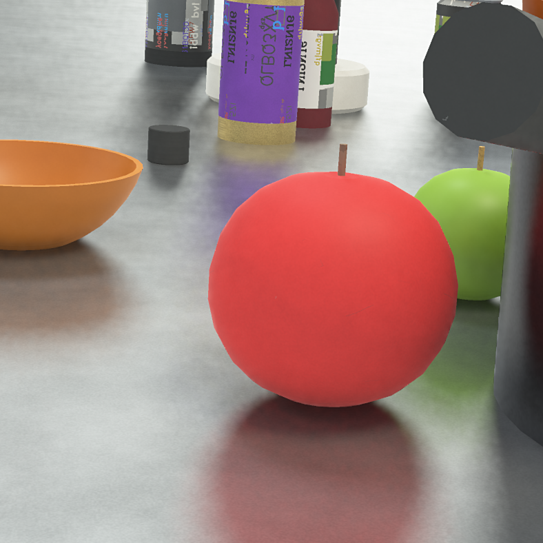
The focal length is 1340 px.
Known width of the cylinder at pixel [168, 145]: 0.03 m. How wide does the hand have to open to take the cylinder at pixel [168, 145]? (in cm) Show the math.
Physical span = 3.0 cm, as given
There's nothing to calculate: the width is 3.0 cm.
